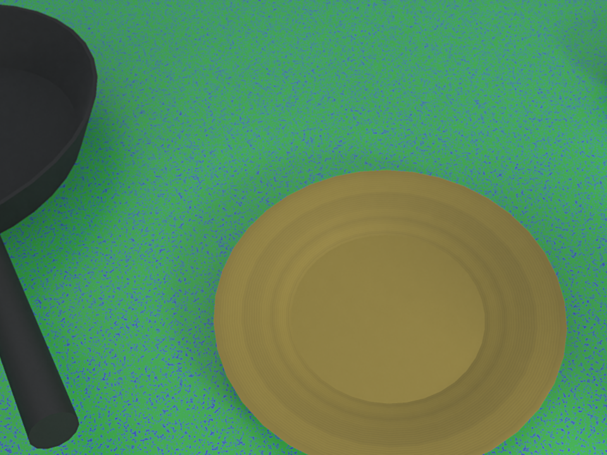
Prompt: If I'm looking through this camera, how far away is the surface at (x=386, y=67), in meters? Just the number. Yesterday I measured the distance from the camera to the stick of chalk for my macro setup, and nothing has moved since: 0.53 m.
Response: 0.551

